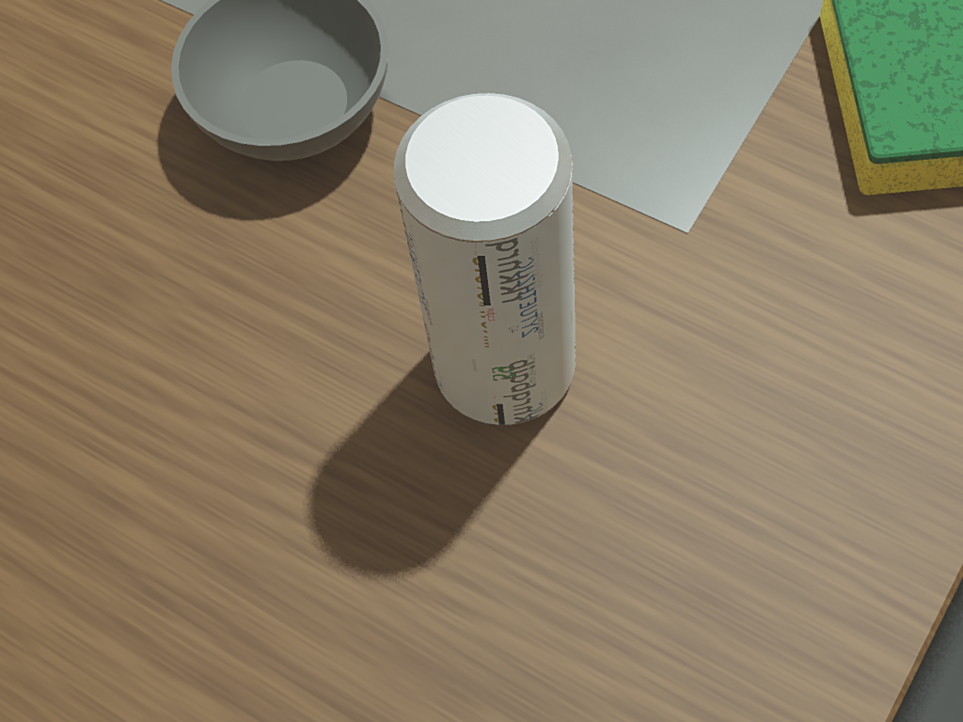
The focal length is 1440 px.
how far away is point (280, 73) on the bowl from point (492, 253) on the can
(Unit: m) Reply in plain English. 0.225m or so.
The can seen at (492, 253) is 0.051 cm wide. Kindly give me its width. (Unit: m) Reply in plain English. It looks closer to 0.051m, so I'd double-check that 0.051 cm.
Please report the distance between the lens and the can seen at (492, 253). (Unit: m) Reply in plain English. 0.42m from the camera.
